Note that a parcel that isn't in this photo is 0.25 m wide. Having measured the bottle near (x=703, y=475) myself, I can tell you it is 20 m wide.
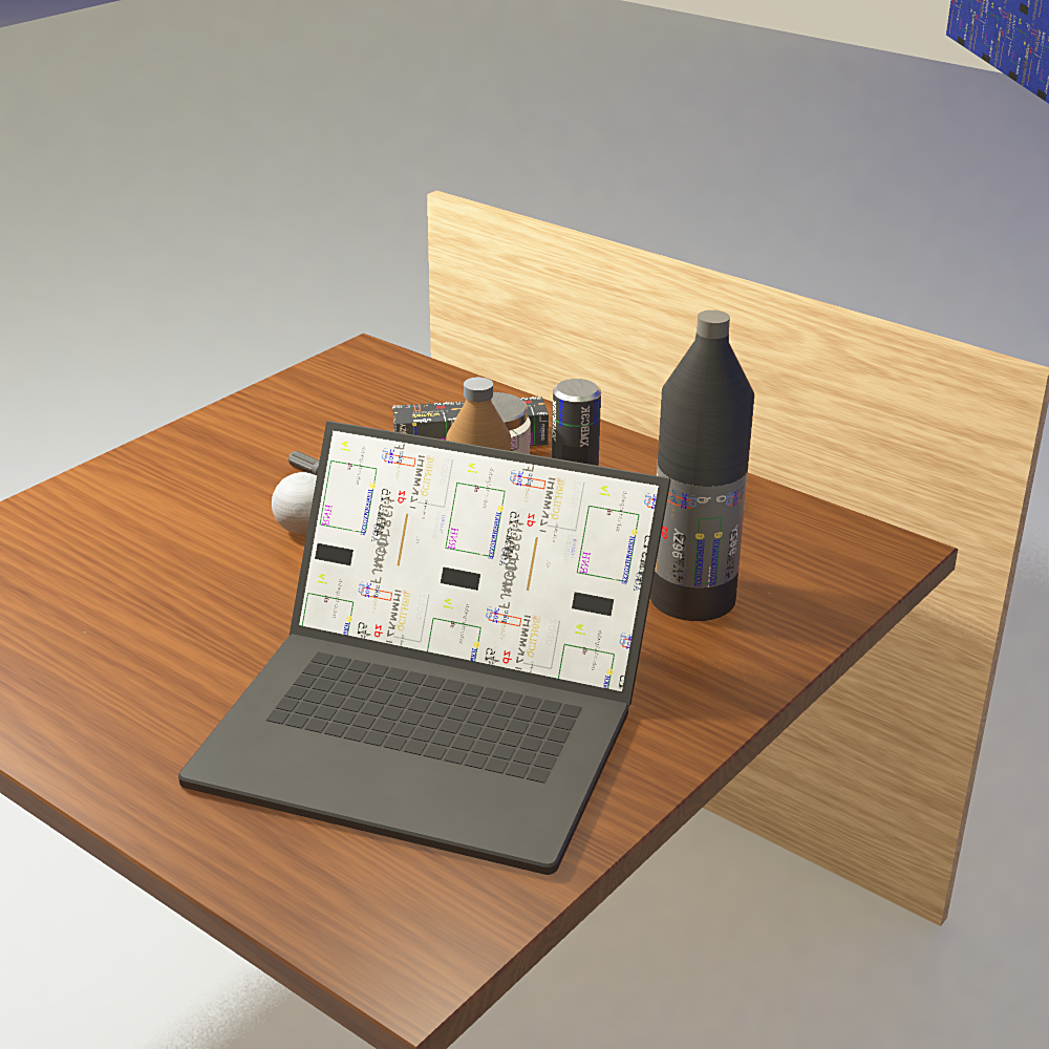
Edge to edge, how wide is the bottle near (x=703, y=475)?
That 20 m doesn't fit this picture. I'd estimate 0.08 m.

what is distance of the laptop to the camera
Around 1.53 m

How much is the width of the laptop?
Around 0.34 m

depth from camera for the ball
Around 1.71 m

